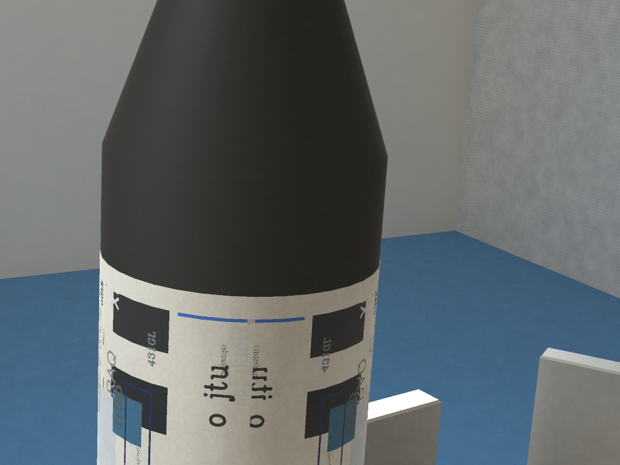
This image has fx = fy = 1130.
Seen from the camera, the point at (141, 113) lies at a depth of 217 millimetres.
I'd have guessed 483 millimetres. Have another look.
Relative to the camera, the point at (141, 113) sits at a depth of 217 millimetres.
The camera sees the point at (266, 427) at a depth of 223 millimetres.
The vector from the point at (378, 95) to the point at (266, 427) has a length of 4188 millimetres.
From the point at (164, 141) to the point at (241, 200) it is 19 millimetres.
